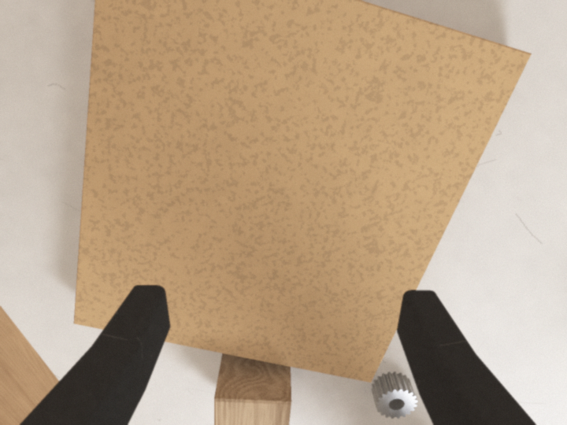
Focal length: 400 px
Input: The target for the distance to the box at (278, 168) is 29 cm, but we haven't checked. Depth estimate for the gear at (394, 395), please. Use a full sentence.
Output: Seen from the camera, the gear at (394, 395) lies at a depth of 30.2 cm.
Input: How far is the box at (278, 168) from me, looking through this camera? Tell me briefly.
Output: The depth at the box at (278, 168) is 22.1 cm.
